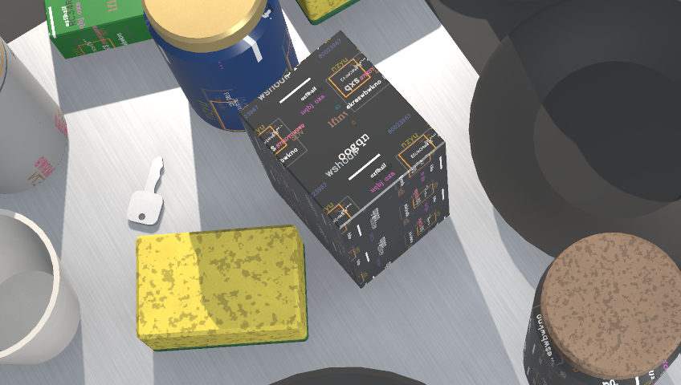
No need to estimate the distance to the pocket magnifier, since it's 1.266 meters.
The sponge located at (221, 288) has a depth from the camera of 0.68 meters.
